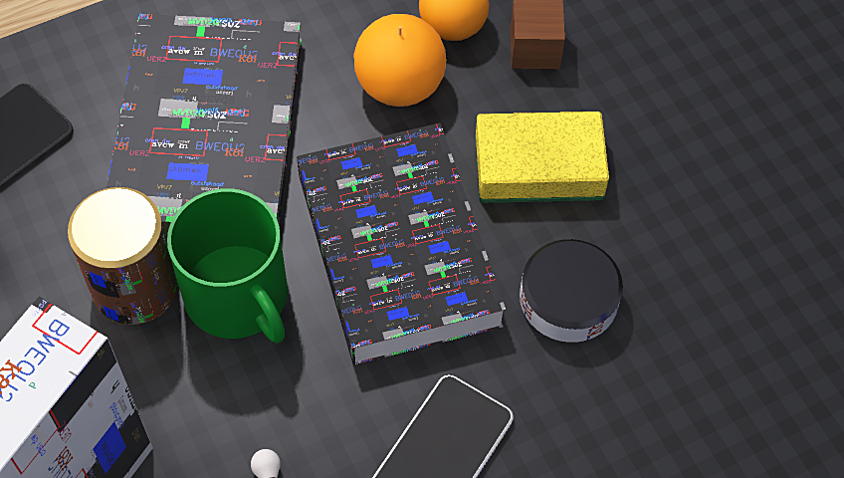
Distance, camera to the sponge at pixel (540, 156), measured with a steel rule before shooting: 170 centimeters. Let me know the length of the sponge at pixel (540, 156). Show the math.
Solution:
Depth = 170.0 cm (as stated)
Edges: (477, 158), (606, 155)
Apparent size = sqrt((606 - 477)^2 + (158 - 155)^2) = 129 px
Focal length ≈ 1430 px
Real size = depth * apparent size / focal length = 170.0 * 129 / 1430 = 15.3 cm
